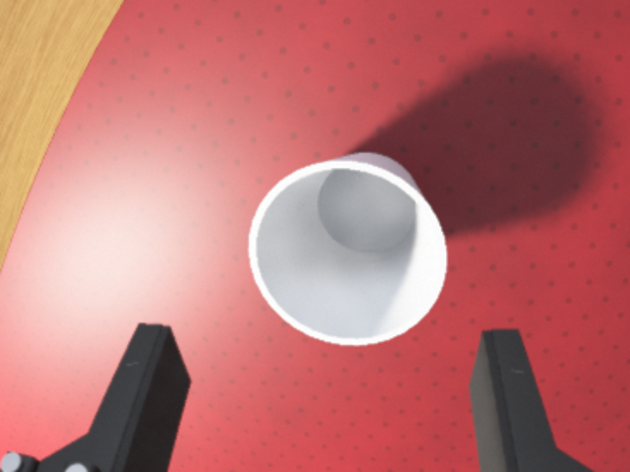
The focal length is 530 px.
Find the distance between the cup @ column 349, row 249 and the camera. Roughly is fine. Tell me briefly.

Somewhere near 0.31 m.

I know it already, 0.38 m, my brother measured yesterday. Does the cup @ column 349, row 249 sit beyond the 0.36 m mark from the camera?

yes

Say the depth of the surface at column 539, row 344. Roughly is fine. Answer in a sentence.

The depth is 0.38 m.

